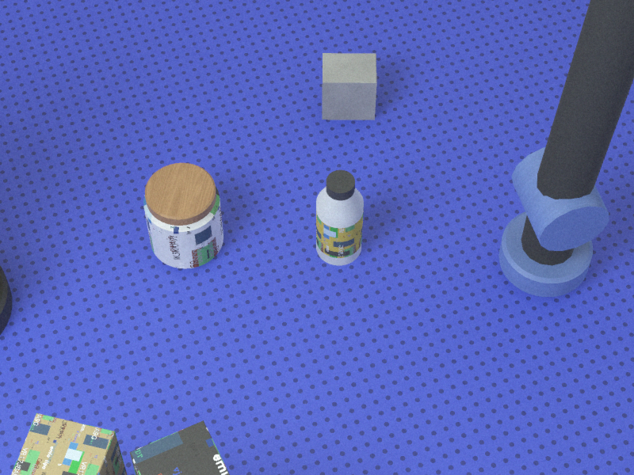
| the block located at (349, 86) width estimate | 0.06 m |
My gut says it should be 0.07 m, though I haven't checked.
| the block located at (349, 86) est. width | 0.06 m |
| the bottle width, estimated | 0.05 m |
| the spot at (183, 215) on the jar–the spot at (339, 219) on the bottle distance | 0.16 m |
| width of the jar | 0.08 m |
